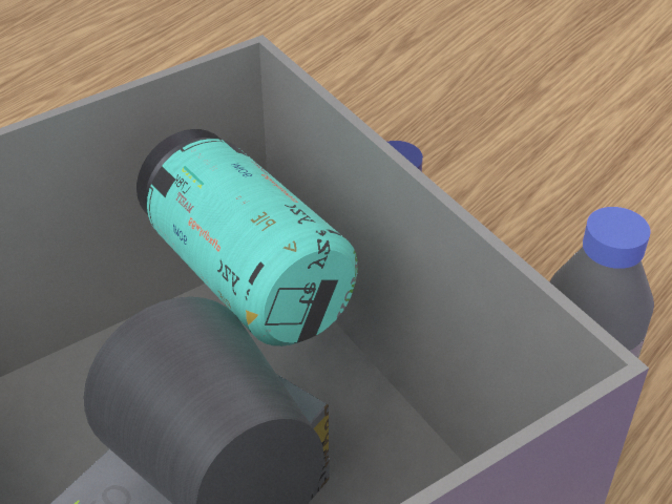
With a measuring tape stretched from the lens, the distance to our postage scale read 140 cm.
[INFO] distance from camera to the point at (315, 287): 48 cm
